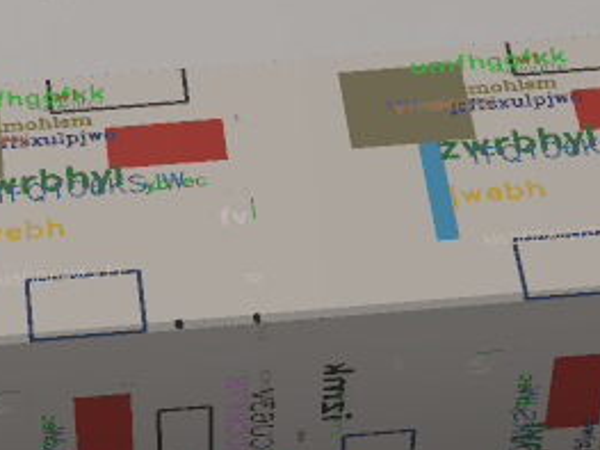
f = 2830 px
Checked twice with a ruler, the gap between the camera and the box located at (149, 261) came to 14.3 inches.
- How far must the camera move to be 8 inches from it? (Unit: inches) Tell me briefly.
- Going by the figure you gave, it's 6.3 inches.
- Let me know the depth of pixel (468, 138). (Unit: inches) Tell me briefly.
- The depth is 14.9 inches.
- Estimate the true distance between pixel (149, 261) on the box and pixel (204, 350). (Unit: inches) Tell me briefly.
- I get 0.5 inches.
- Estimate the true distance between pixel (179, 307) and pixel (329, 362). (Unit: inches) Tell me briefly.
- I get 0.9 inches.
